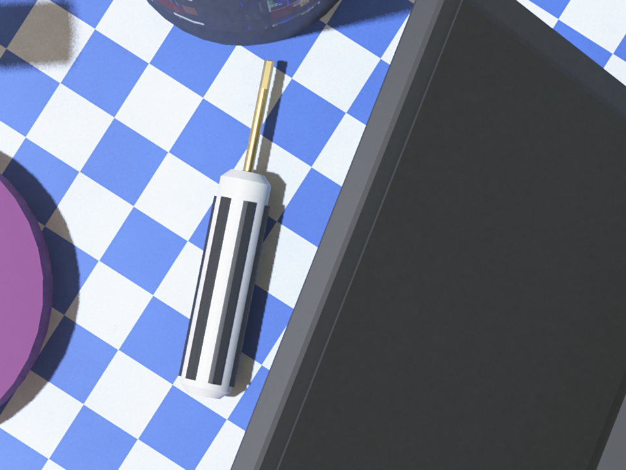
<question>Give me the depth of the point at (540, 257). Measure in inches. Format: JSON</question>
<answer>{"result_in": 23.6}</answer>
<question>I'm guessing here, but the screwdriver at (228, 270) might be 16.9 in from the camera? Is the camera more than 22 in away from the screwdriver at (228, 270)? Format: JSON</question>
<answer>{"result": true}</answer>
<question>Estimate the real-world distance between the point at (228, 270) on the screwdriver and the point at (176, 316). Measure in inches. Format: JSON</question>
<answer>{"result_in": 1.2}</answer>
